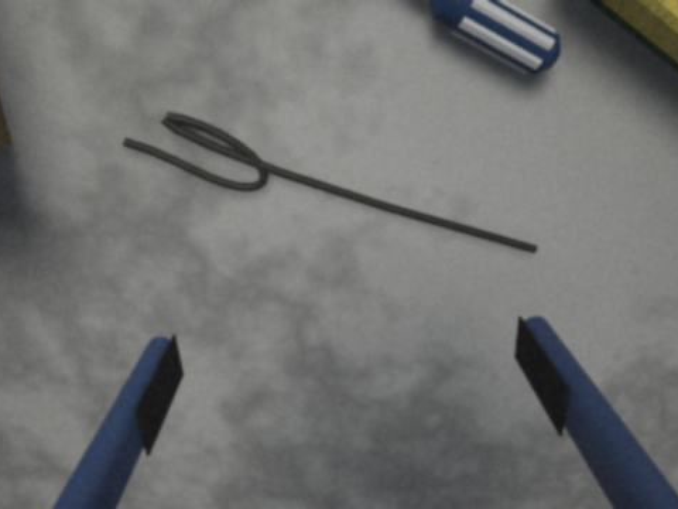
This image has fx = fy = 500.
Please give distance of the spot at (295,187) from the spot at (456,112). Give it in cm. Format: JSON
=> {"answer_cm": 6.1}
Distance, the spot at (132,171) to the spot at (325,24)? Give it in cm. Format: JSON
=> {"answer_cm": 8.3}
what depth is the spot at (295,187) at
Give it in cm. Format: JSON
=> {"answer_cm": 17.9}
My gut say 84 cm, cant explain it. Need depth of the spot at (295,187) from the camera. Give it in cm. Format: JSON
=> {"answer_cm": 17.9}
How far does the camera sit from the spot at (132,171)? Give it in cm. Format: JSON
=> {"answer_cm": 17.6}
